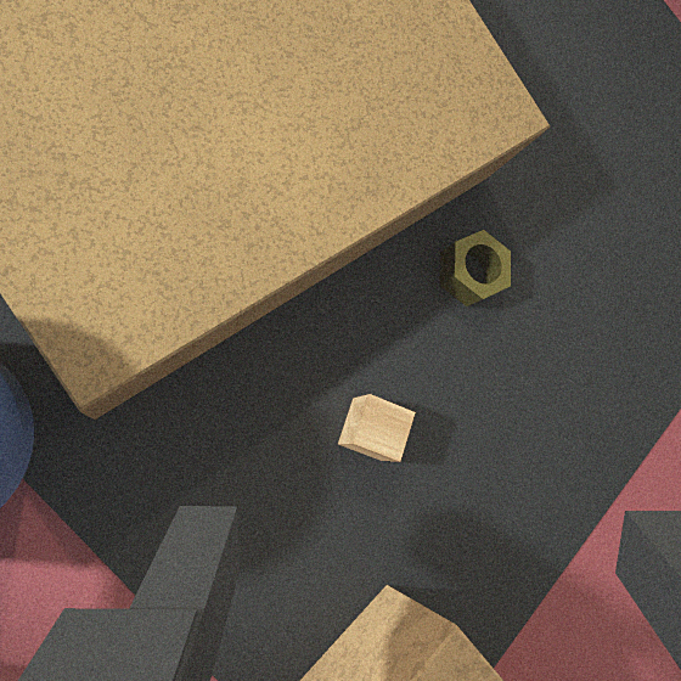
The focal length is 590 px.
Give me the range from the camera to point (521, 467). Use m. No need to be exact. About 0.24 meters.
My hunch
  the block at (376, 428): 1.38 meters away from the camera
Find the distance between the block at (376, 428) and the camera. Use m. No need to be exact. About 0.21 meters.
